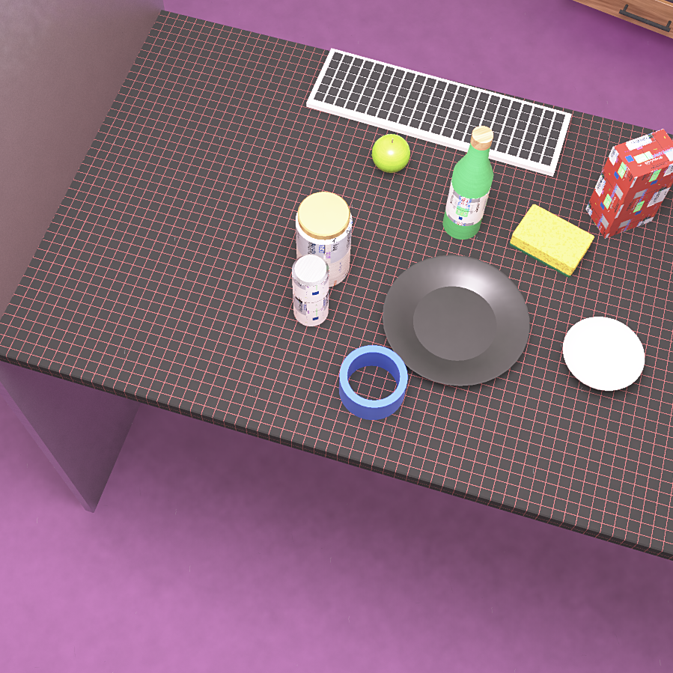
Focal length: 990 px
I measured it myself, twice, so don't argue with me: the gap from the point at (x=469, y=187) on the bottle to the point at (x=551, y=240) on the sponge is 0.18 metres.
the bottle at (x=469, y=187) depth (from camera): 1.46 metres.
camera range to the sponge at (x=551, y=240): 1.55 metres.
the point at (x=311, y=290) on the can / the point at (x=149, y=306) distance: 0.28 metres.
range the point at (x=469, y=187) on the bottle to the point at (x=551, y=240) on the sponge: 0.18 metres.
